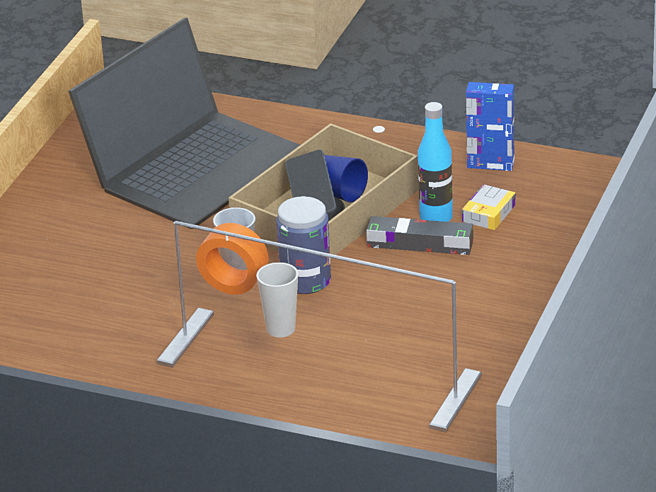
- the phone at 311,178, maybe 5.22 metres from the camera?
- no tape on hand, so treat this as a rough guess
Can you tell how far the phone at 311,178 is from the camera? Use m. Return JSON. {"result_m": 4.88}
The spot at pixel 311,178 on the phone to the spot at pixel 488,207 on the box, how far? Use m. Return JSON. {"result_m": 0.32}
